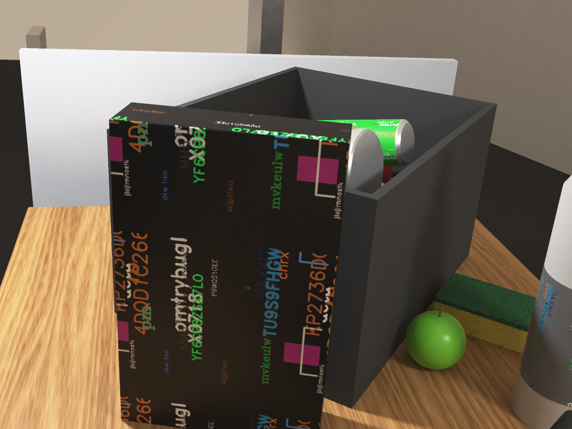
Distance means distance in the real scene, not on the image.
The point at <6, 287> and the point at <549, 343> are 61.1 centimetres apart.
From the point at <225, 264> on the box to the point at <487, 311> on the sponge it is 36.5 centimetres.
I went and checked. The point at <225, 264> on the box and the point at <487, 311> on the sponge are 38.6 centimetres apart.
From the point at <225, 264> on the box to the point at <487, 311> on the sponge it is 38.6 centimetres.
